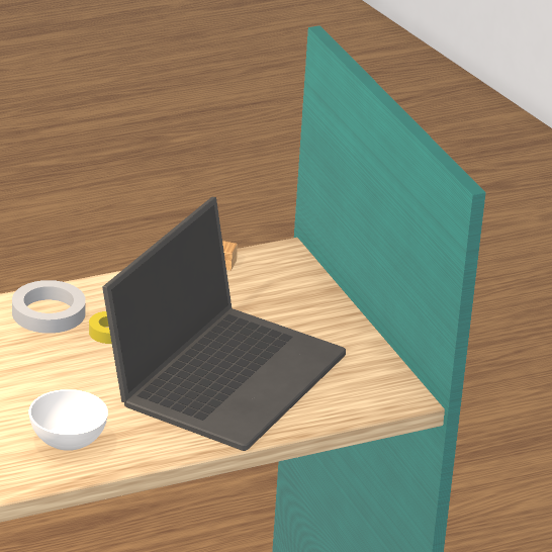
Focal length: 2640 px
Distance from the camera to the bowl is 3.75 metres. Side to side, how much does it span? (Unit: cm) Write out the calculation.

Depth = 375.0 cm (from the question)
Endpoints: (30, 420), (106, 420)
Apparent span = 106 - 30 = 76 px
Actual span = depth * apparent span / focal length = 375.0 * 76 / 2640 = 10.8 cm
